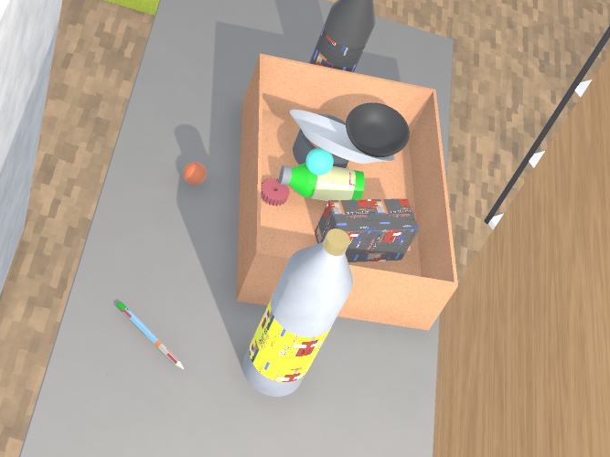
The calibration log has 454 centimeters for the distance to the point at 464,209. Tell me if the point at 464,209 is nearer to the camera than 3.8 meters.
Nope.
